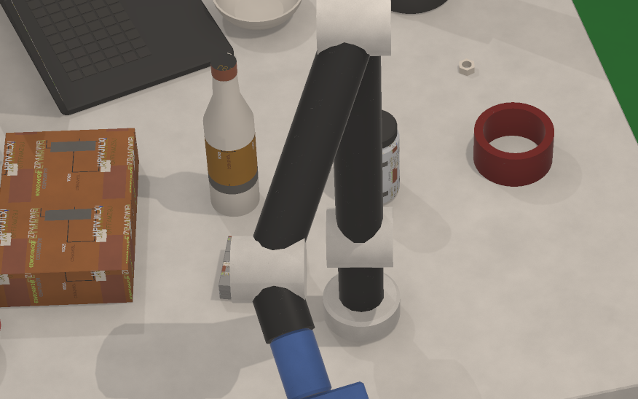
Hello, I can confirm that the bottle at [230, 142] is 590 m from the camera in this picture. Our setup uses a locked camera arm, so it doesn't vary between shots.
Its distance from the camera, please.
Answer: 590 m can't be right. It looks like about 2.55 m.
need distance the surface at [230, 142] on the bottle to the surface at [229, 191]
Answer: approximately 0.08 m
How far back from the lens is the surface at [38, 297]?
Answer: approximately 2.55 m
